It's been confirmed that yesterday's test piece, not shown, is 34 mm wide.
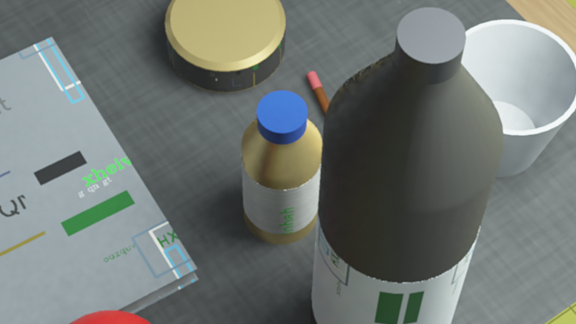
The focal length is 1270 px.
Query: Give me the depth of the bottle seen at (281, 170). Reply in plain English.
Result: The depth is 770 mm.
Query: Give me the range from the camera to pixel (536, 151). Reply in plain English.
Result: The camera is 846 mm from pixel (536, 151).
